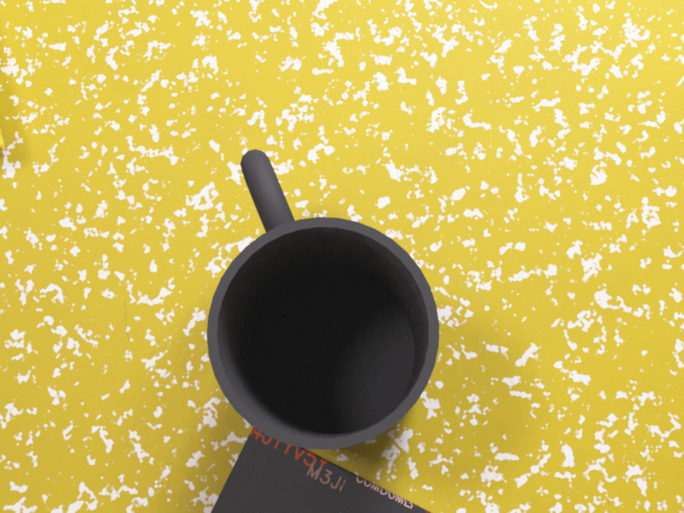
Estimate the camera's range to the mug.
357 mm
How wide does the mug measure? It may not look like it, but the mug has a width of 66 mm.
66 mm
